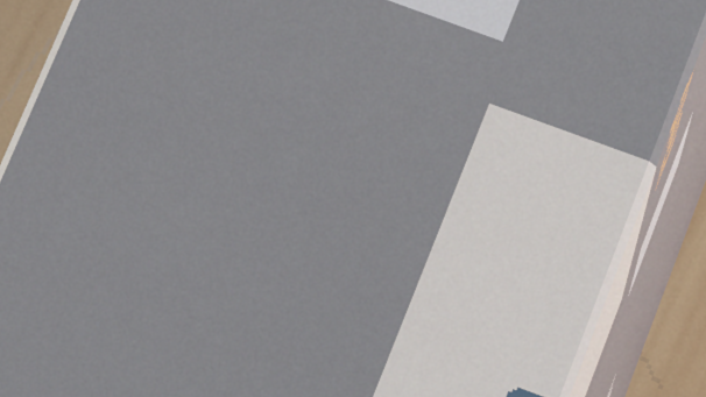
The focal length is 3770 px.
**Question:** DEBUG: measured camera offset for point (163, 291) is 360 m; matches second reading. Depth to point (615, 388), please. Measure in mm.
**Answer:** That's 516 mm.

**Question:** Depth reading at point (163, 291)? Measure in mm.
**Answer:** Roughly 357 mm. The 360 m figure must have the wrong number or unit.

